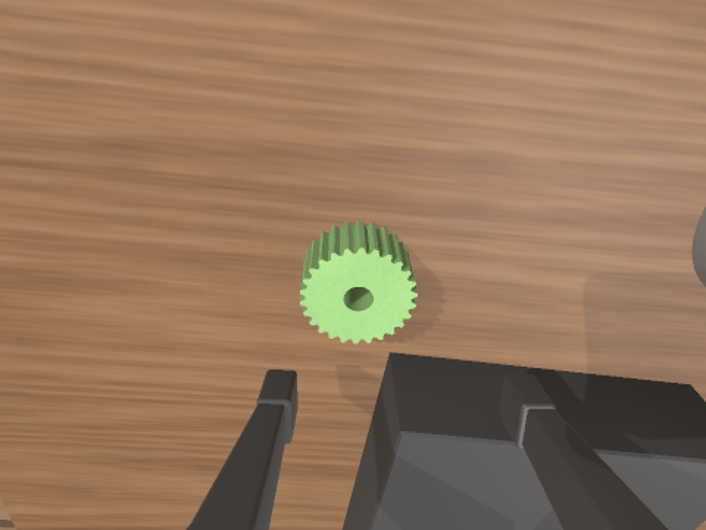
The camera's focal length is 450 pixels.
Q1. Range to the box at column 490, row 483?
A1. Around 138 millimetres

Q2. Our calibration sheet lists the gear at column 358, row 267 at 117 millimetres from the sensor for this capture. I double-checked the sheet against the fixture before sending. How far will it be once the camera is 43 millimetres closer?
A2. 74 millimetres

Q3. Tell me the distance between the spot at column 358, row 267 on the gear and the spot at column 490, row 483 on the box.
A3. Around 80 millimetres

